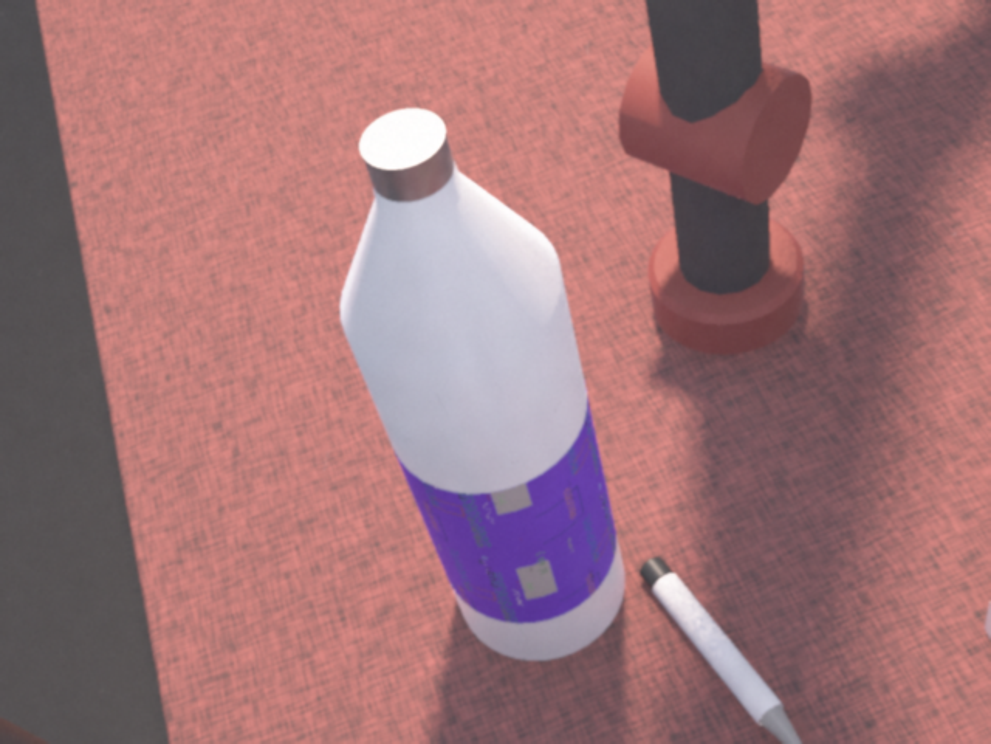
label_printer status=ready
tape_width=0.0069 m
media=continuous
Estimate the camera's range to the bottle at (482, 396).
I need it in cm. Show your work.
Physical size: about 8.4 cm
Edges: (376, 406), (579, 362)
Size in pixels = sqrt((579 - 376)^2 + (406 - 362)^2) = 208 px
Focal length: about 1320 px
Depth = focal length * physical size / size in pixels = 1320 * 8.4 / 208 = 53.3 cm
